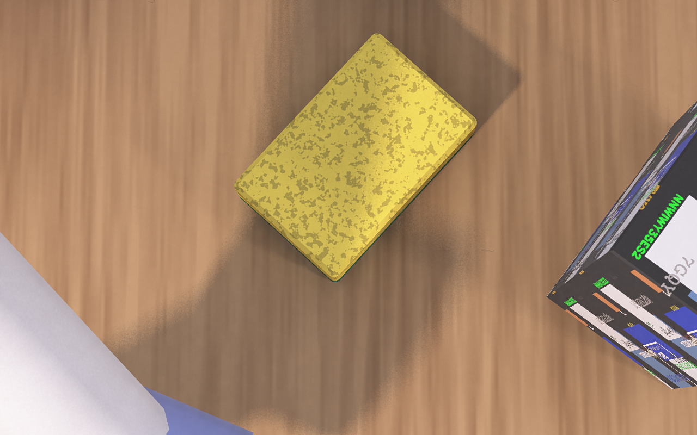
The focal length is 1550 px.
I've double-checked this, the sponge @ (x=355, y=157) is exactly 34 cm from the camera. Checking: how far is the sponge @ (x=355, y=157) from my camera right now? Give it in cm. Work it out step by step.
Distance ≈ 34.0 cm (from the question)
Answer: 34.0 cm
